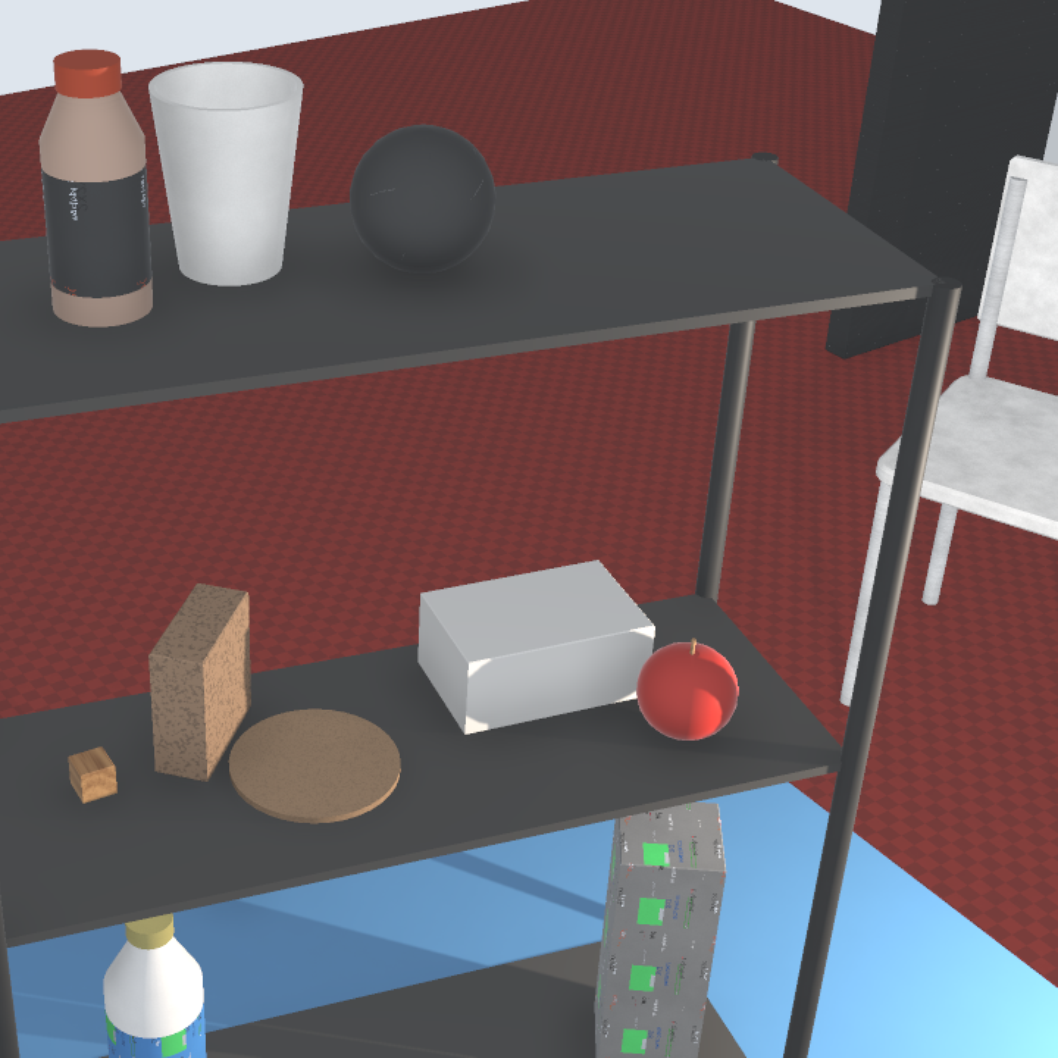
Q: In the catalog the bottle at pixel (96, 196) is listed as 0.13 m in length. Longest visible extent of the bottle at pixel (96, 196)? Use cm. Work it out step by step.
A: True size = 13.0 cm, as given
There's nothing to calculate: the length is 13.0 cm.
